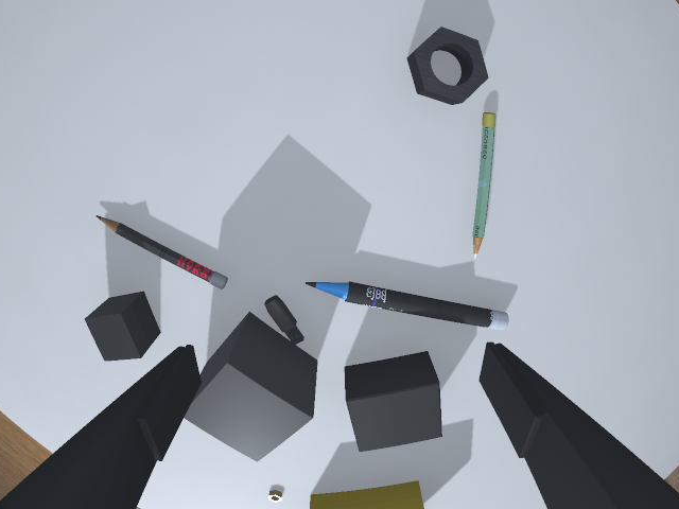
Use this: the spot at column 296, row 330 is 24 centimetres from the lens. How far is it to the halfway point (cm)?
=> 12 centimetres
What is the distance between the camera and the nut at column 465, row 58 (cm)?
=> 18.2 centimetres
